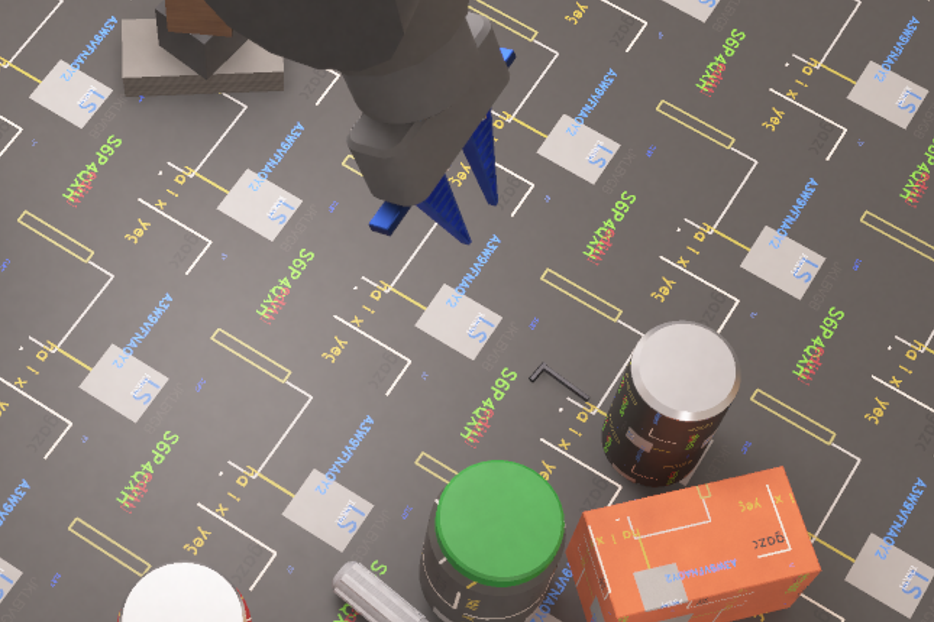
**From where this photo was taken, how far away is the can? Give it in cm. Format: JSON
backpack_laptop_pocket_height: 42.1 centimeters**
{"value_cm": 111.3}

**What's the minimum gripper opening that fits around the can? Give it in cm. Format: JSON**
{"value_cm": 6.3}

